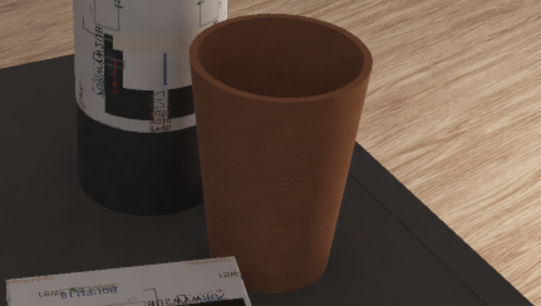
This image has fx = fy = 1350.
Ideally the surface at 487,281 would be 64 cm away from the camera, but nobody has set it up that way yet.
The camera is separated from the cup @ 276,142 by 46.7 cm.
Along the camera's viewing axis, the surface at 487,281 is 52.5 cm out.
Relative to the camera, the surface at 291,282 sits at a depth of 51.2 cm.
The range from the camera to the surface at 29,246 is 53.1 cm.
